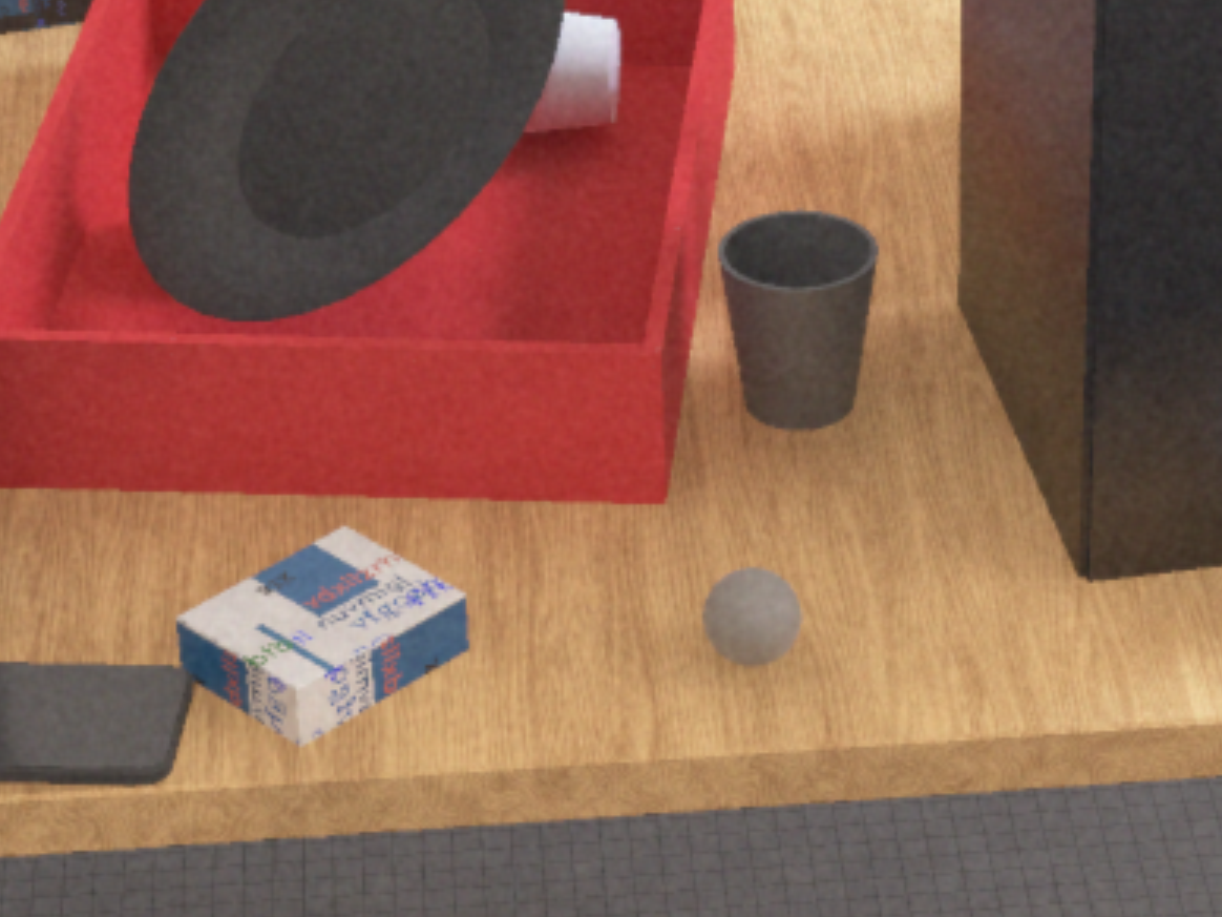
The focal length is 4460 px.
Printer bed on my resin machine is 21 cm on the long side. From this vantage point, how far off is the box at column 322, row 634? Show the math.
Real size ≈ 9.7 cm
Edge pixels: (218, 694), (426, 574)
Apparent size = √((426 - 218)² + (694 - 574)²) = 240 px
Depth = focal length · real size / apparent size = 4460 · 9.7 / 240 = 180.3 cm
